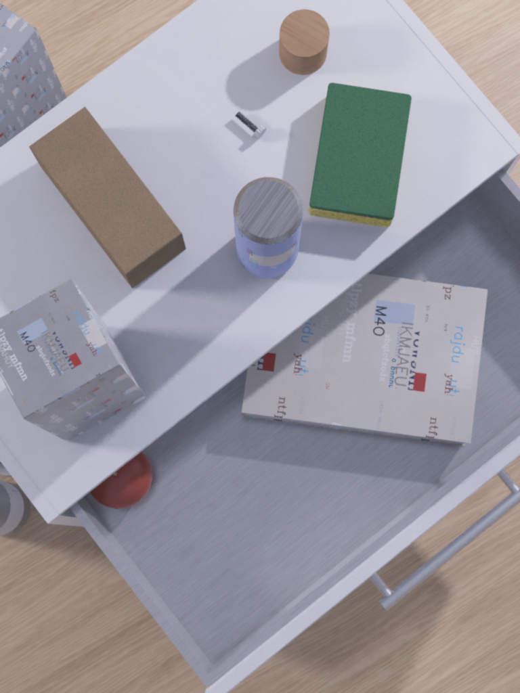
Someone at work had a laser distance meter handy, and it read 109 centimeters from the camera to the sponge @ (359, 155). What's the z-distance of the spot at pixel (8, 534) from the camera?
142.1 centimeters
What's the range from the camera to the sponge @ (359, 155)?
109 centimeters
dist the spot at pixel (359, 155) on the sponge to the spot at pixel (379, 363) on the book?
19.9 centimeters
